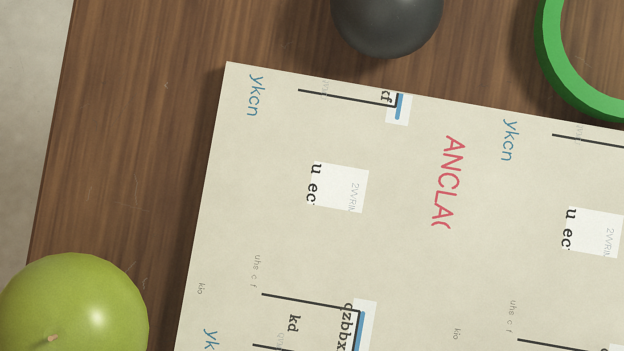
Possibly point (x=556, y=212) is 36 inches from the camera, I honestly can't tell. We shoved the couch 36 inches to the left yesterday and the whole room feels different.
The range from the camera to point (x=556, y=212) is 24 inches.
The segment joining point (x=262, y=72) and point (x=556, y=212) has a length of 6 inches.
